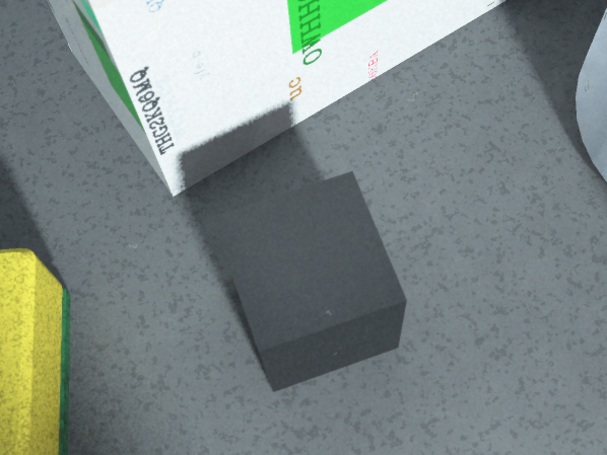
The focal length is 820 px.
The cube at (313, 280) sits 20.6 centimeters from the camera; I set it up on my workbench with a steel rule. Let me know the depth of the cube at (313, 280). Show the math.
Distance from the camera = 20.6 cm (given)
No estimate is needed, so the answer is 20.6 cm.
